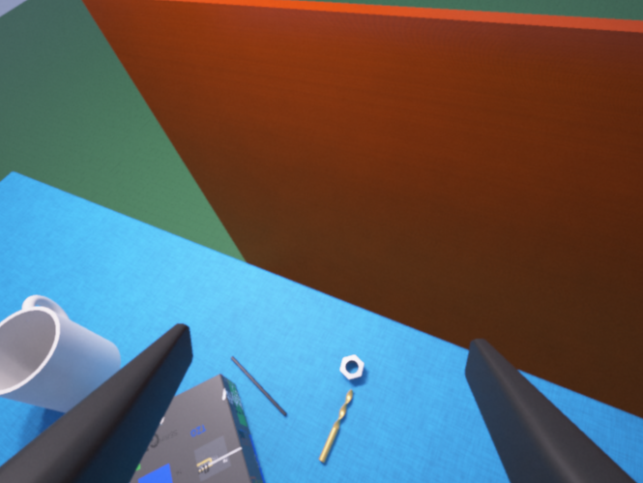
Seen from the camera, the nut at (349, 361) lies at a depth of 34.1cm.
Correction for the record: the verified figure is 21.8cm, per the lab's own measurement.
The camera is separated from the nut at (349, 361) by 21.8cm.
